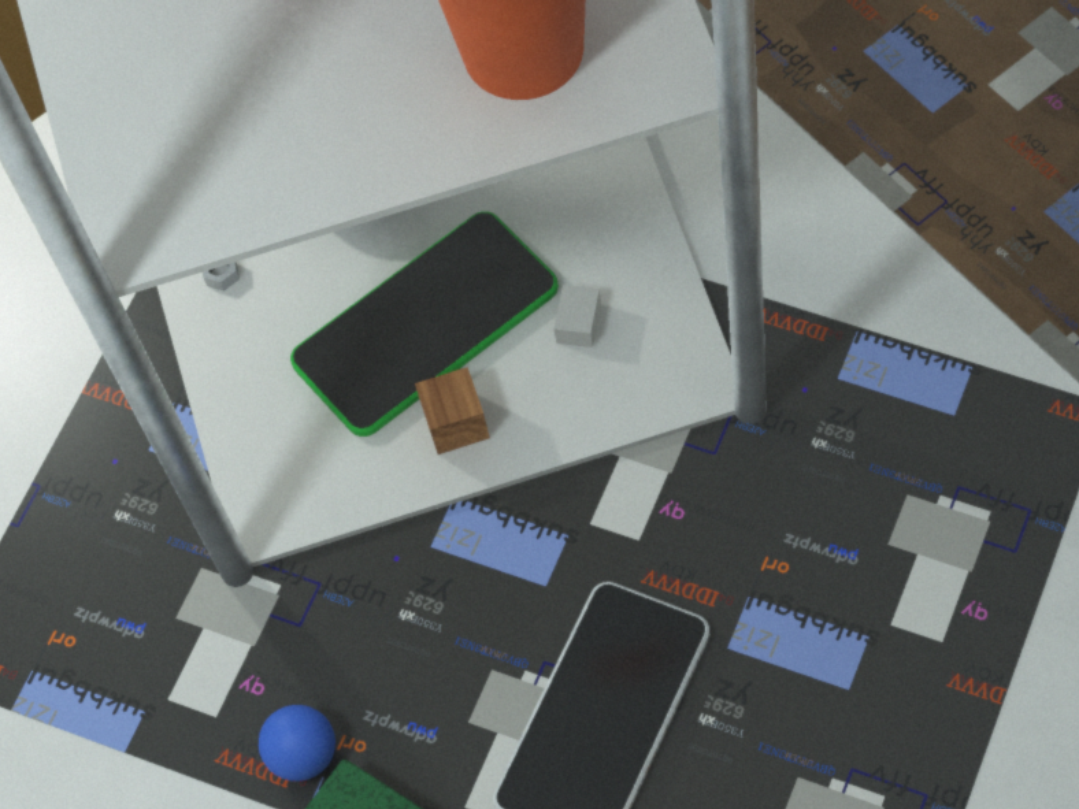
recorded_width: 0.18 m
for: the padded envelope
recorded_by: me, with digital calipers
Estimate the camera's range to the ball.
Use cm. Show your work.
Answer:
Physical span ≈ 3.9 cm
Endpoints: (259, 743), (334, 743)
Span in pixels = 334 − 259 = 75 px
Focal length ≈ 2450 px
Depth = focal length × physical span ÷ span in pixels = 2450 × 3.9 ÷ 75 = 127.4 cm
